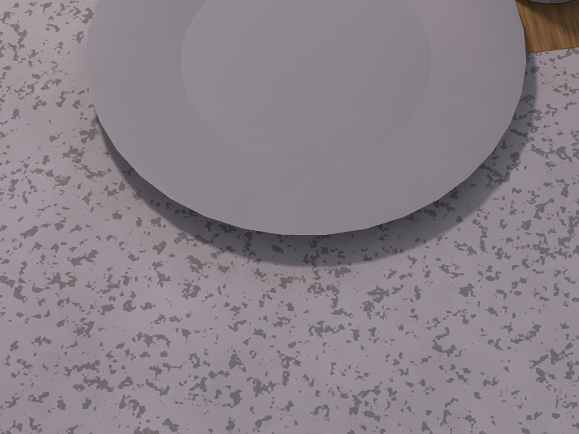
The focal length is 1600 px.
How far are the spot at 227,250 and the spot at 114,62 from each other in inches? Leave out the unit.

5.5

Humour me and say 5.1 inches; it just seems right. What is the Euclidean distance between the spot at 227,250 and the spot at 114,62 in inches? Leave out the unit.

5.5

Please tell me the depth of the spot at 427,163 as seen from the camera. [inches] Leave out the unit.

35.9

